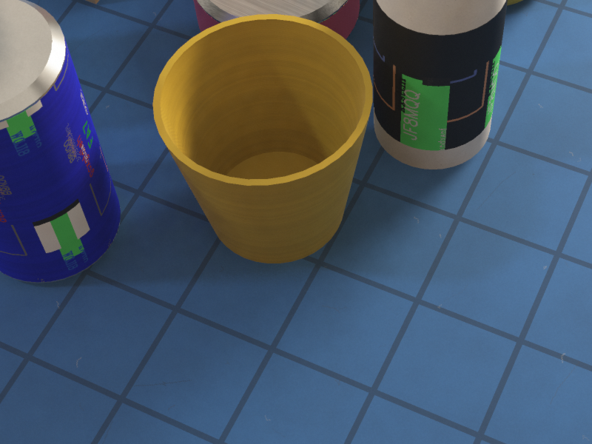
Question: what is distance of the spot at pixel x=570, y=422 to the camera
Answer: Approx. 471 millimetres.

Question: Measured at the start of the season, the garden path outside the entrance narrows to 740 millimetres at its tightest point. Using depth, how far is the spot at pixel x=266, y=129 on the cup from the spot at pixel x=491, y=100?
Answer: Approx. 105 millimetres.

